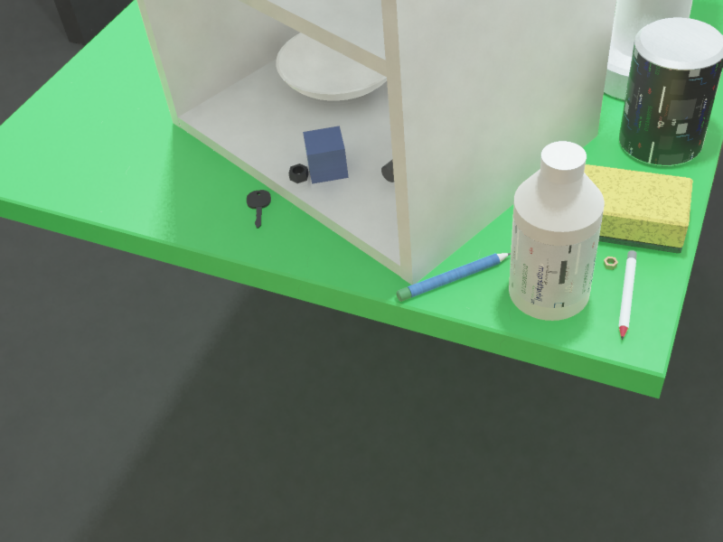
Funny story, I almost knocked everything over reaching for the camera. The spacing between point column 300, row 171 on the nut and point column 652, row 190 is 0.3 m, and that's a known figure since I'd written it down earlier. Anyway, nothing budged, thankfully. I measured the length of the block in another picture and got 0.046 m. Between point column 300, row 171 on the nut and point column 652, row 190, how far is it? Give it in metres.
0.3 m, going by the figure you gave.
